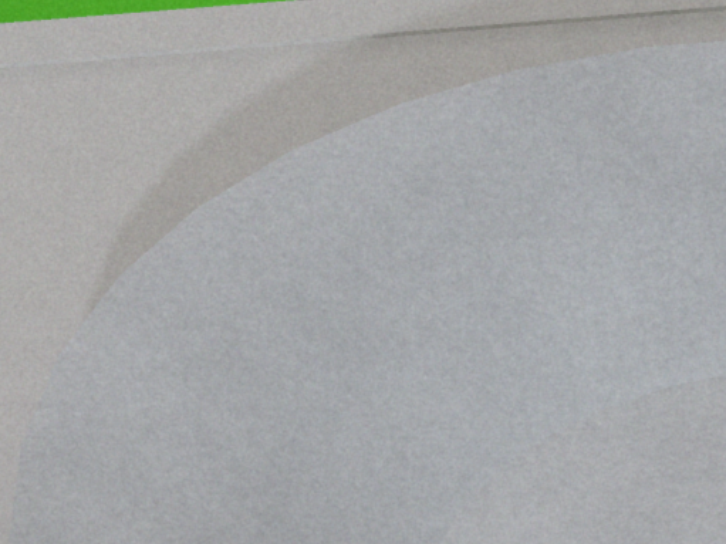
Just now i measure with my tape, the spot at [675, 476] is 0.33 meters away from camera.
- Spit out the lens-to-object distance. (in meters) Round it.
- 0.33 meters
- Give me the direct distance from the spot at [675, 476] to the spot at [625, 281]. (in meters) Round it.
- 0.02 meters
